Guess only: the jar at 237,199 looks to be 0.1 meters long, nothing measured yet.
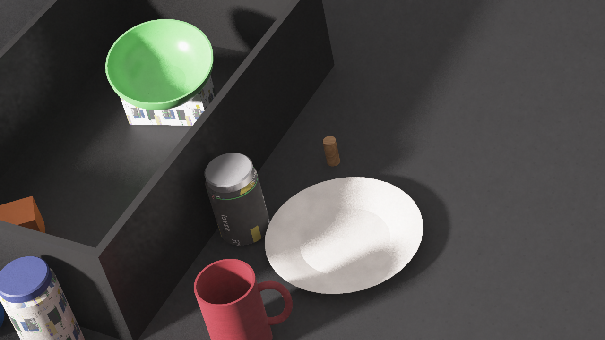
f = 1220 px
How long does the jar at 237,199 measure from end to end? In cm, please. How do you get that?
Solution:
Distance from the camera ≈ 167.0 cm
Opposite edges: (224, 154), (249, 244)
Span in the image = √((249 - 224)² + (244 - 154)²) = 93 px
Physical span = distance from the camera × span in the image / focal length = 167.0 × 93 / 1220 = 12.7 cm
